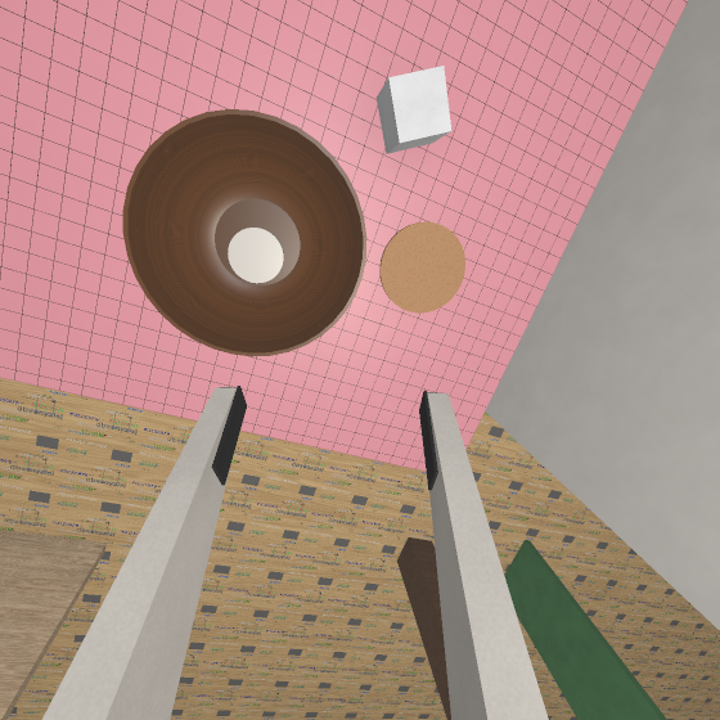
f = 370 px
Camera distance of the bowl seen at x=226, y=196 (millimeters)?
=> The depth of the bowl seen at x=226, y=196 is 309 millimetres.
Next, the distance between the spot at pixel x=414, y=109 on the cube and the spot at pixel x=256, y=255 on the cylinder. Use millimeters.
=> Going straight from the spot at pixel x=414, y=109 on the cube to the spot at pixel x=256, y=255 on the cylinder covers 167 millimetres.
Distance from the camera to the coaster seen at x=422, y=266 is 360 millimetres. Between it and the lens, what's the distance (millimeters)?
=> The z-distance from the camera to the coaster seen at x=422, y=266 is 360 millimetres.
